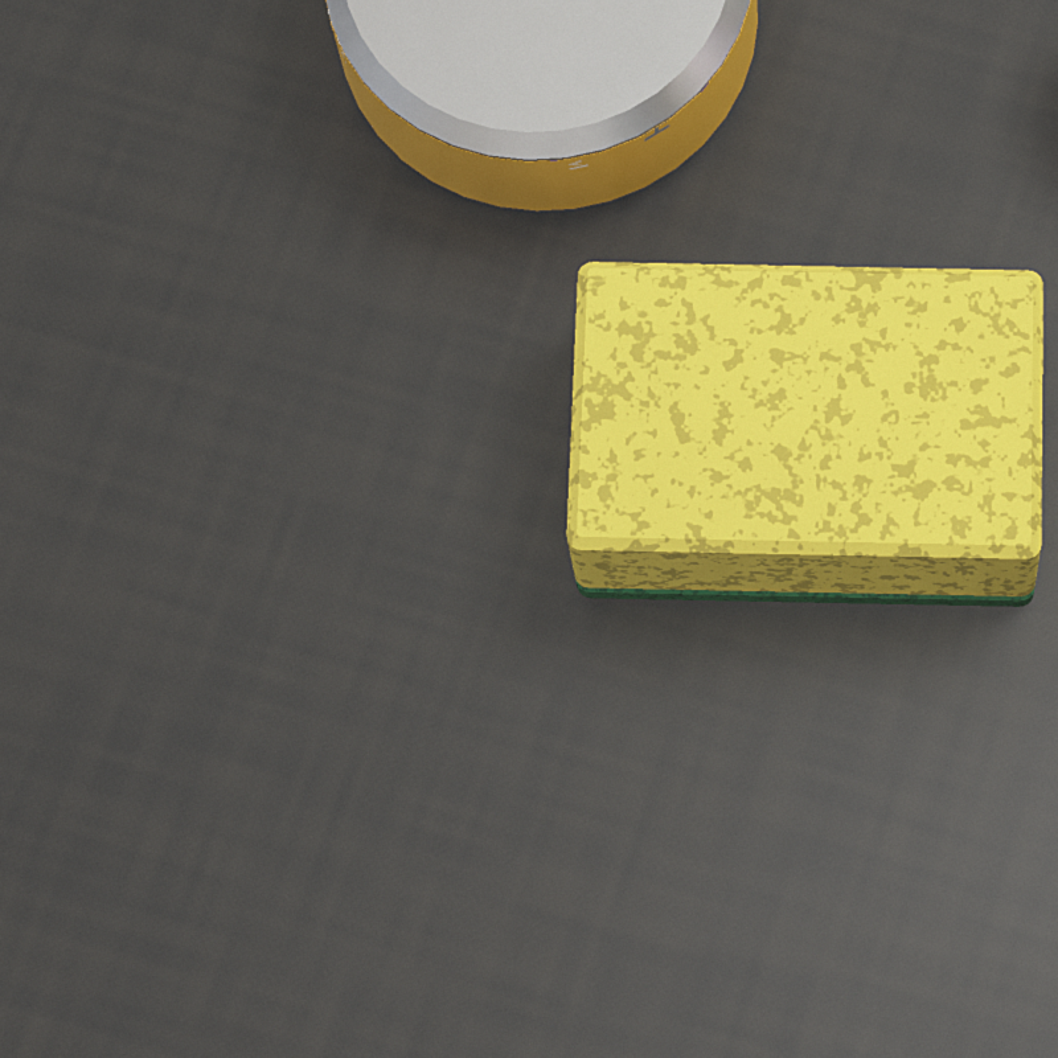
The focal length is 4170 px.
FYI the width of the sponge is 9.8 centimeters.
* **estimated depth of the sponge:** 87.1 centimeters
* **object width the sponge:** 9.8 centimeters
